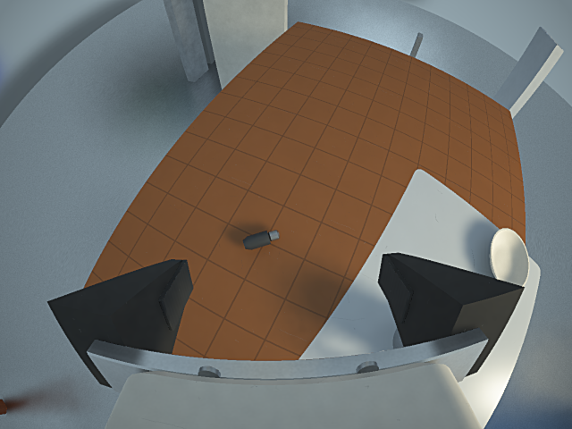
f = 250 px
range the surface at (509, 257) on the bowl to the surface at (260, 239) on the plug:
42.5 centimetres
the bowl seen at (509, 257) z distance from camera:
31.8 centimetres
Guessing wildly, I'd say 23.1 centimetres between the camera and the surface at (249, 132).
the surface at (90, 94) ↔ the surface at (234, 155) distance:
245.1 centimetres
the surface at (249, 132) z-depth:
41.1 centimetres
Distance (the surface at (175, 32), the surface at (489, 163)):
179.8 centimetres
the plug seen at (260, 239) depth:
31.9 centimetres
